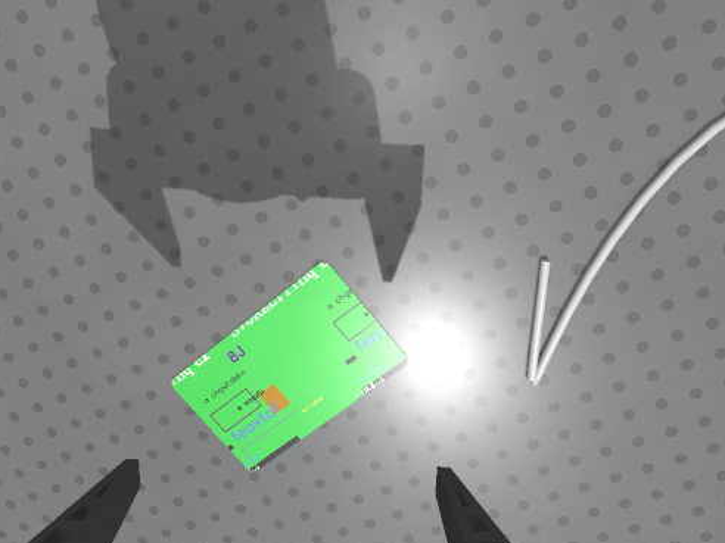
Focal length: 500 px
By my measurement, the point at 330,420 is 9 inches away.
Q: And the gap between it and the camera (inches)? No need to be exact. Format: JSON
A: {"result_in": 9}
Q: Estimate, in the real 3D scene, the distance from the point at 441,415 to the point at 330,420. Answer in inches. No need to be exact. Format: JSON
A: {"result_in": 2}
